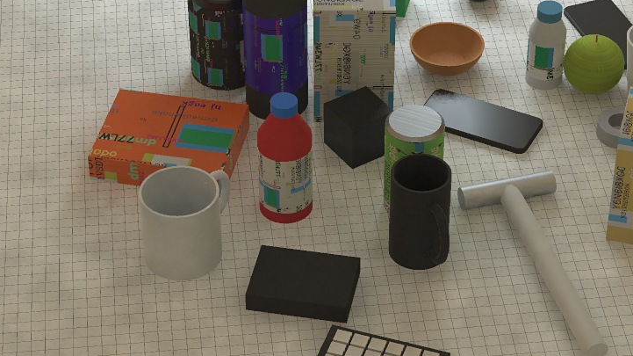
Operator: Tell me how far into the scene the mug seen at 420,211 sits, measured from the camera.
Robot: approximately 2.02 meters
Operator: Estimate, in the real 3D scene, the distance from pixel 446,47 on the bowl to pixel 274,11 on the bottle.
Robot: approximately 0.3 meters
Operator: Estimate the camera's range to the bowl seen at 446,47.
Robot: approximately 2.38 meters
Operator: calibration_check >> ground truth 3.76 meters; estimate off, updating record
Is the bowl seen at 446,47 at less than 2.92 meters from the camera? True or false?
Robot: false
